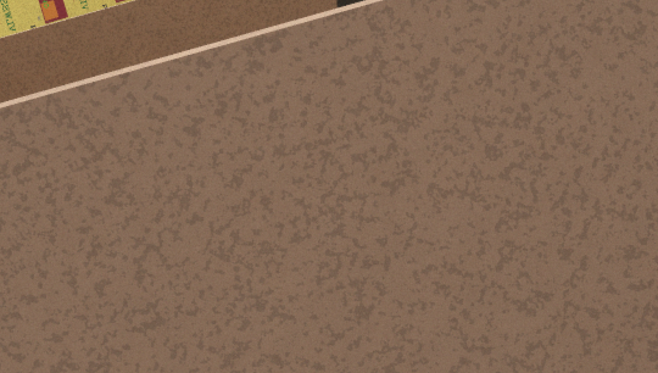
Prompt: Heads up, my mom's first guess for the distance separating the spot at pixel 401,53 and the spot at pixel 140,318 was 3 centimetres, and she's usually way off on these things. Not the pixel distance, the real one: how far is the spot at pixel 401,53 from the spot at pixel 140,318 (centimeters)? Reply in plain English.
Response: roughly 3.6 centimetres

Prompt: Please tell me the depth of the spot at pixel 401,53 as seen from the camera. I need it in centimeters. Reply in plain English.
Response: I'd say 16.3 centimetres.

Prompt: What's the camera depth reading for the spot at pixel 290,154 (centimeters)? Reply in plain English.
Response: It's 16.4 centimetres away.

